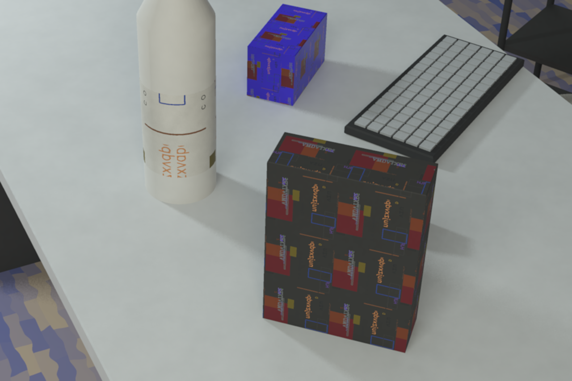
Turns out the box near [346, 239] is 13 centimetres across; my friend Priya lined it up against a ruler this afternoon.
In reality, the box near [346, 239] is 13 centimetres wide.
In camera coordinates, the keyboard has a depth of 124 centimetres.
